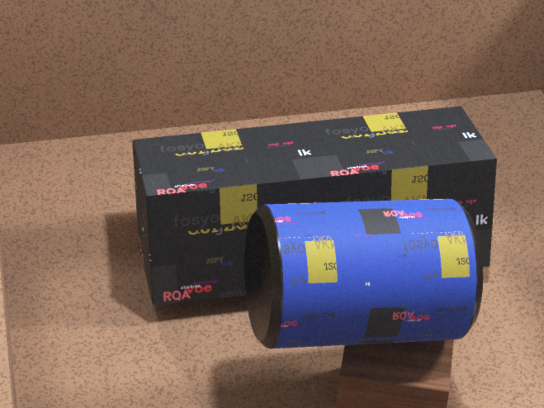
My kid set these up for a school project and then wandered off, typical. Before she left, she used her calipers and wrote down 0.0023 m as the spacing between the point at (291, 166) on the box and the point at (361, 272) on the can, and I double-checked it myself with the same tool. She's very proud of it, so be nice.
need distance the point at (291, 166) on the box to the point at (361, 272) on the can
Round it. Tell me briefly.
0.0023 m can't be right. It looks like about 0.14 m.

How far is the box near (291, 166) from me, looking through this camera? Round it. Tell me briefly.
Its depth is about 0.9 m.

